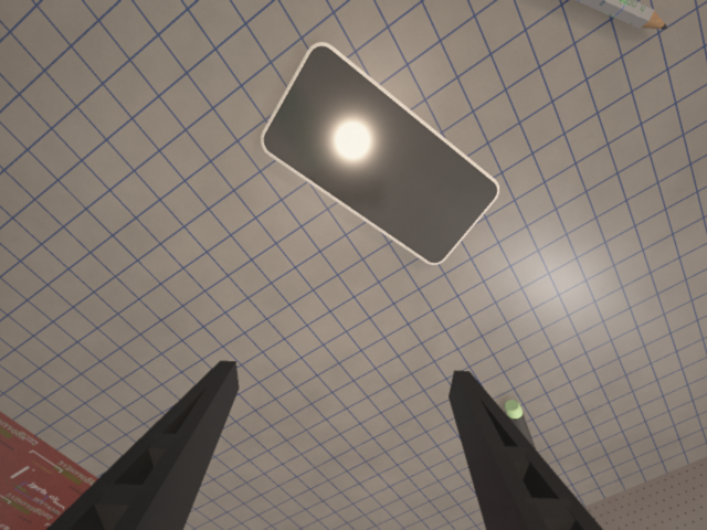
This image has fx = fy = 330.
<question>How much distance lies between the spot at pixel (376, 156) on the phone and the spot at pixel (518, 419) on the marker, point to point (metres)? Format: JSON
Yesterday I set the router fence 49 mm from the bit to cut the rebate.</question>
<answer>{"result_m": 0.253}</answer>
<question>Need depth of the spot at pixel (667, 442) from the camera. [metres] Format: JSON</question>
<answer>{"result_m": 0.317}</answer>
